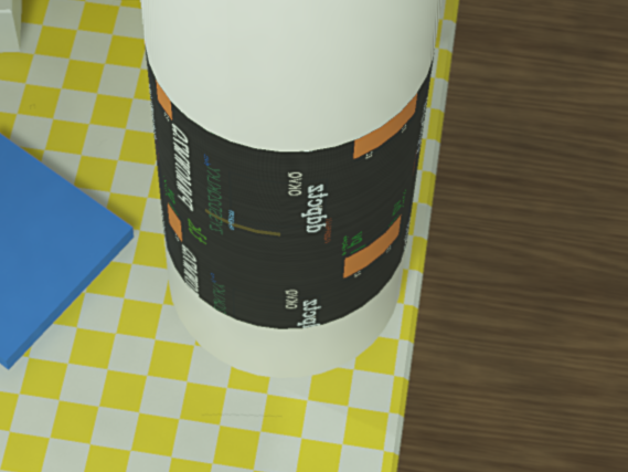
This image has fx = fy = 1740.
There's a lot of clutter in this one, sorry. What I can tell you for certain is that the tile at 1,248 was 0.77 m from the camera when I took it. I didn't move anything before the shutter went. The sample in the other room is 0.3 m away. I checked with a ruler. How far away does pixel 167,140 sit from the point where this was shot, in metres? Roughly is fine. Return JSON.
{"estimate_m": 0.63}
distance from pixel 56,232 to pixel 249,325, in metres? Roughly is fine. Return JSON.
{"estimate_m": 0.11}
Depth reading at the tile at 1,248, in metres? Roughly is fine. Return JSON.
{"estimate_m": 0.77}
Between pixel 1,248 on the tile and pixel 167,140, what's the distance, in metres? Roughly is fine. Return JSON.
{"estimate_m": 0.17}
